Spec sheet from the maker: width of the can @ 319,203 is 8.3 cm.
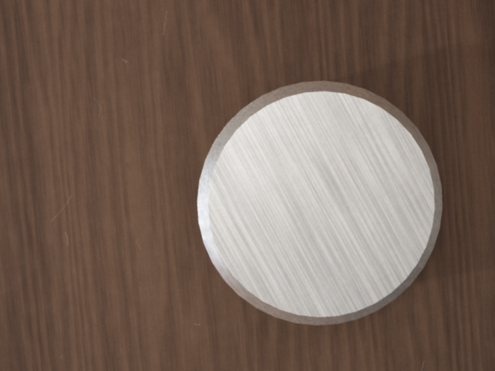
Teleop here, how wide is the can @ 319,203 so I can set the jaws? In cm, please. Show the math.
Actual span = 8.3 cm (from the question)
So the width is 8.3 cm.
